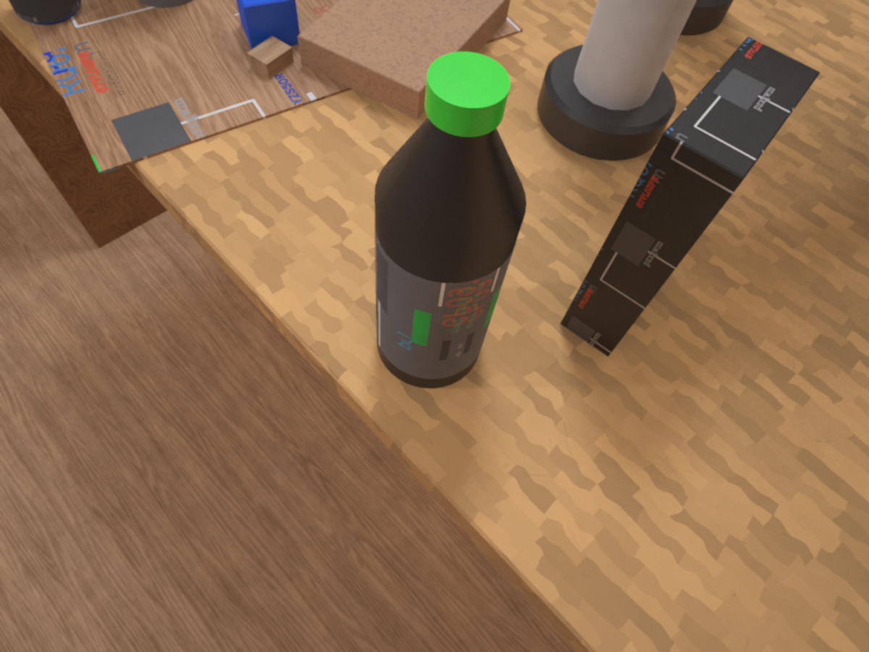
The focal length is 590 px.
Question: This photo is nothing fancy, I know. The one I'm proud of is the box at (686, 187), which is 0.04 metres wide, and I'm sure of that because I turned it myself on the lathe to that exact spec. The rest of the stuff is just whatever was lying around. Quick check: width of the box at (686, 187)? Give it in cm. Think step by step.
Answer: True span = 4.0 cm, as given
Answer: 4.0 cm
